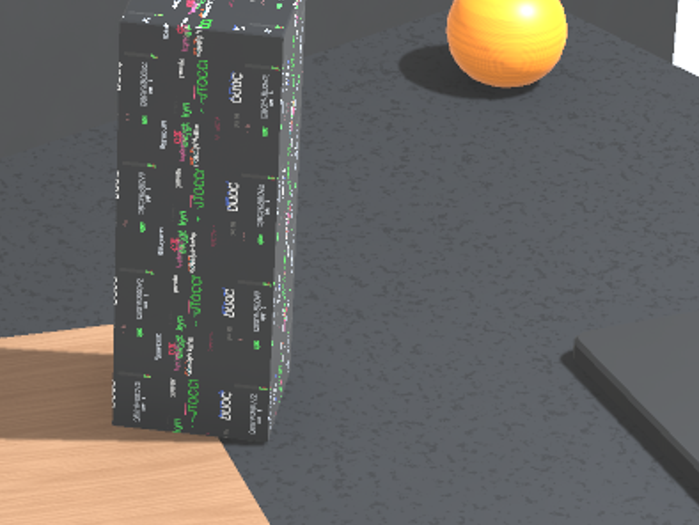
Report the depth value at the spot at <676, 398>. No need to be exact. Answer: 6 ft.
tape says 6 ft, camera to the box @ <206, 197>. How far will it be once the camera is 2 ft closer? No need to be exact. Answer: 4 ft.
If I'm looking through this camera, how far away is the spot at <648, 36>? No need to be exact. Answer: 12 ft.
